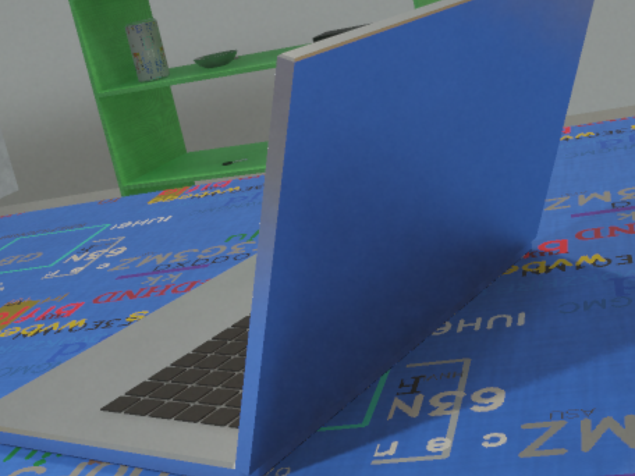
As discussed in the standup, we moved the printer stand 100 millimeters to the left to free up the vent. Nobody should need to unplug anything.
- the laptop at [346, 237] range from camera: 468 millimeters
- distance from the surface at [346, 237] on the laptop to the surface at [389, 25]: 98 millimeters
